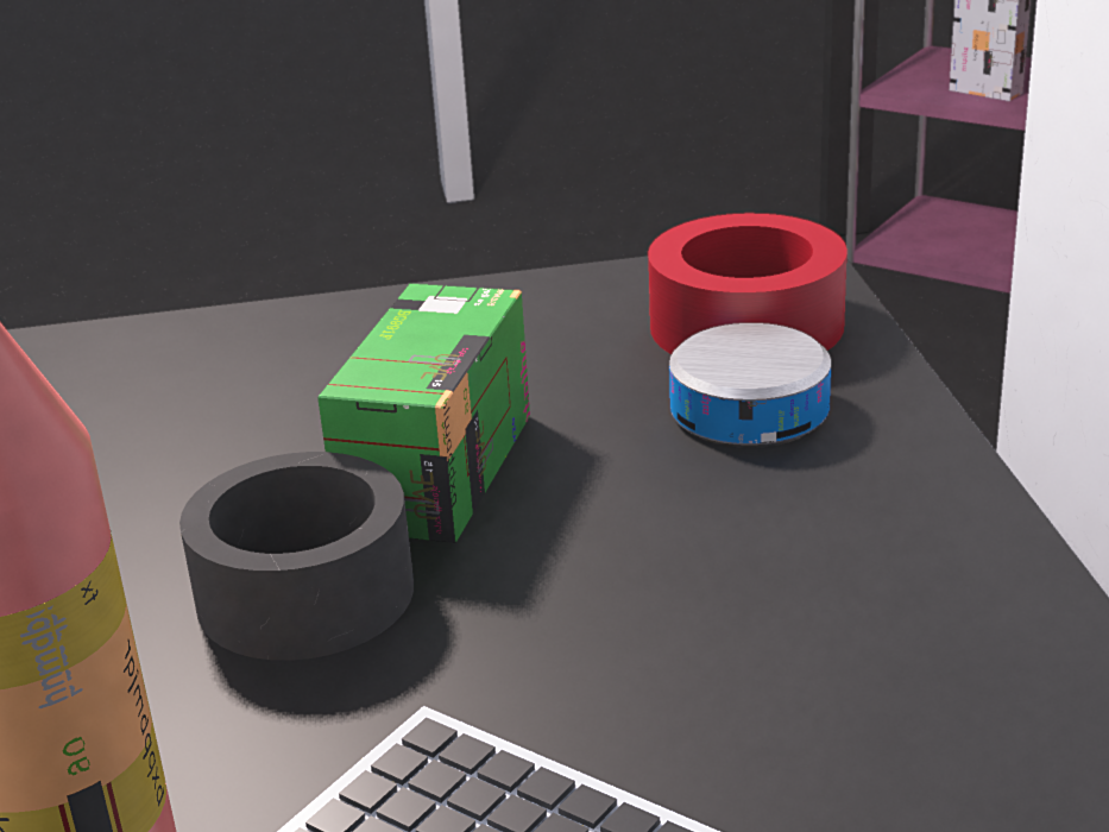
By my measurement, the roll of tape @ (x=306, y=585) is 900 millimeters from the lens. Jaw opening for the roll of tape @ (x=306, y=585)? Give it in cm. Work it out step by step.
Distance = 90.0 cm (your figure)
Edge pixels: (189, 574), (408, 537)
Size in the image = √((408 - 189)² + (574 - 537)²) = 222 px
Focal length ≈ 1700 px
Physical size = distance · size in the image / focal length = 90.0 · 222 / 1700 = 11.8 cm
